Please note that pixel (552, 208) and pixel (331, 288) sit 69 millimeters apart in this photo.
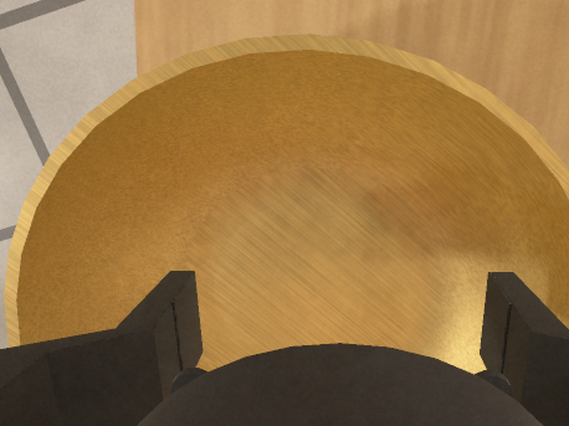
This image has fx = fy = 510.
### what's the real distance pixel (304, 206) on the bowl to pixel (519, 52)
73 millimeters

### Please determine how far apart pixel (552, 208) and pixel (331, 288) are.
69 millimeters

